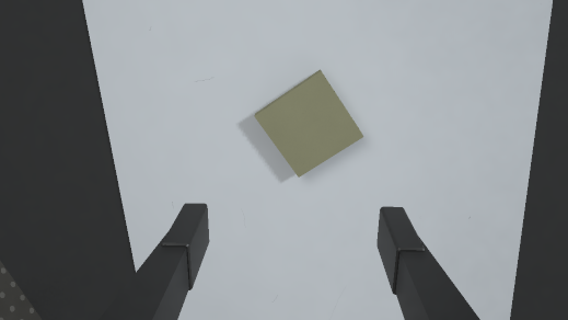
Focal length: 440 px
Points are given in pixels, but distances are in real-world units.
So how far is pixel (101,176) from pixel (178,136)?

0.067 metres.

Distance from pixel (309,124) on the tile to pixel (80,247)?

0.2 metres.

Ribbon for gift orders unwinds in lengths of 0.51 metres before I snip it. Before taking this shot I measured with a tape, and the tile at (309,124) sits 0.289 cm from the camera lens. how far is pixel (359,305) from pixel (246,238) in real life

0.105 metres.

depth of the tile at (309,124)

Roughly 0.289 metres. The 0.289 cm figure must have the wrong number or unit.

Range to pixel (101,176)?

0.318 metres.

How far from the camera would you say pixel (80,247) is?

0.339 metres.

